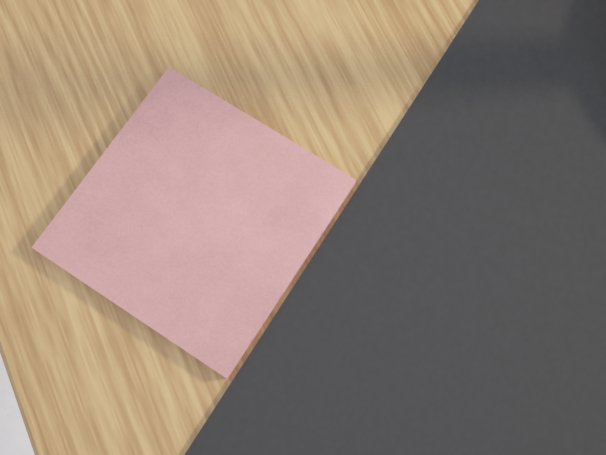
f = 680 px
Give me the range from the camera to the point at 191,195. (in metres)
0.233

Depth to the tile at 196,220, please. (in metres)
0.231

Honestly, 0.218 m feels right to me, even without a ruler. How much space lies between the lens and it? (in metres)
0.231

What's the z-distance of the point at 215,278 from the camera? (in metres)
0.226

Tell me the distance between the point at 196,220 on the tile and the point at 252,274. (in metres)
0.027

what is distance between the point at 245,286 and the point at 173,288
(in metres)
0.024

